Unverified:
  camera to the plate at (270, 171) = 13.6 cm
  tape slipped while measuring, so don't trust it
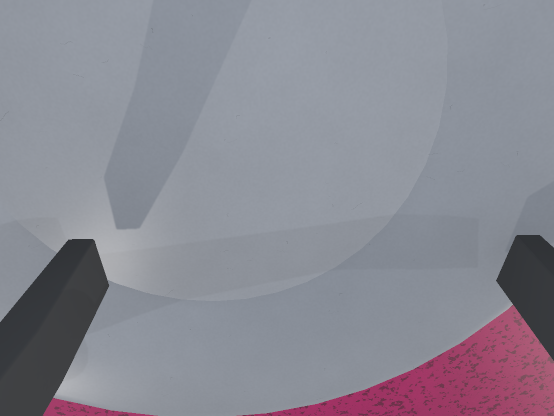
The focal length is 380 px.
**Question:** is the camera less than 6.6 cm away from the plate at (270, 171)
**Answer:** no

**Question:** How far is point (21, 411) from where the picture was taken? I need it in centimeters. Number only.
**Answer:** 6.8

